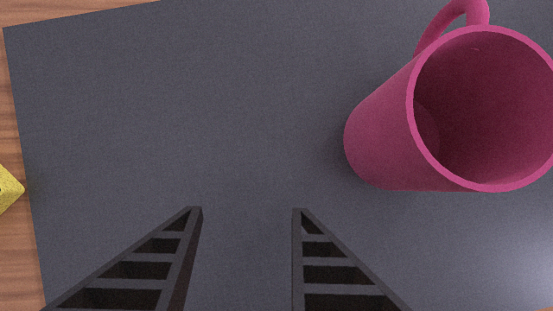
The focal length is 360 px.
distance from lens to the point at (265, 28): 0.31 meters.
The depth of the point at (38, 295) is 0.28 meters.
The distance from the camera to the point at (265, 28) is 0.31 meters.
